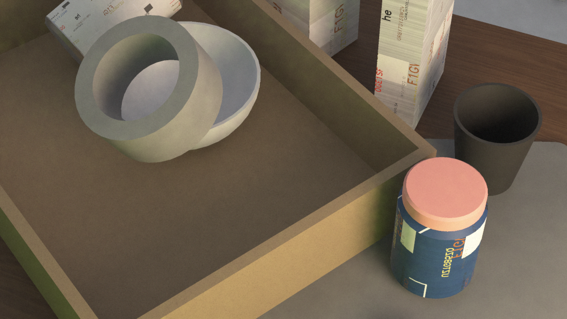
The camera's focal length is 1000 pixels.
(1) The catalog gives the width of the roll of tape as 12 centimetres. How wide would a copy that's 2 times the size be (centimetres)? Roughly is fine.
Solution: 24 centimetres
